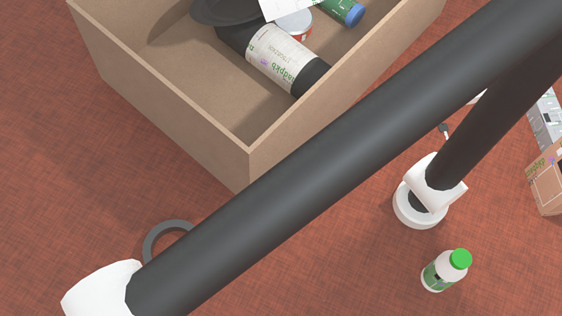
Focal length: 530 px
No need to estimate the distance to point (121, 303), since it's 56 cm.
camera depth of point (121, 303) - 56 cm
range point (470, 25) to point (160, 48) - 106.7 cm
